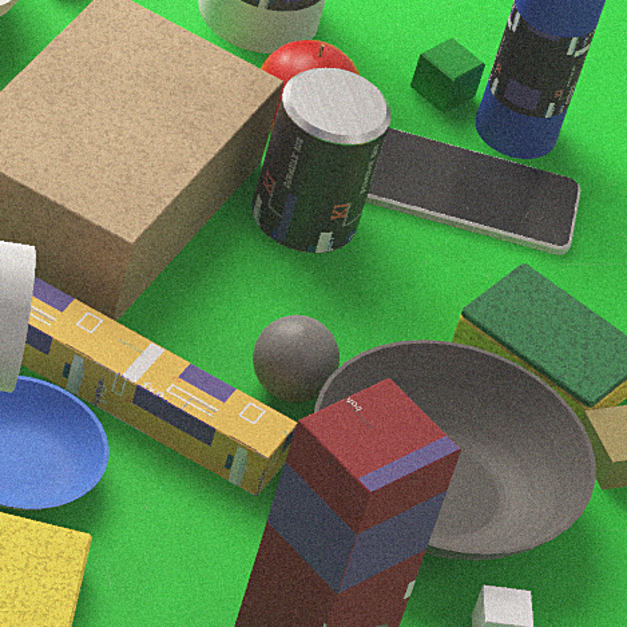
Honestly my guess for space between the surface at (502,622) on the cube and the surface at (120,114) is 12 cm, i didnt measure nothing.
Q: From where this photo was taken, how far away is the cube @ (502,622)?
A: 256 cm
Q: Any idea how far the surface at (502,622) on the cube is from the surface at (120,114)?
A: 45 cm
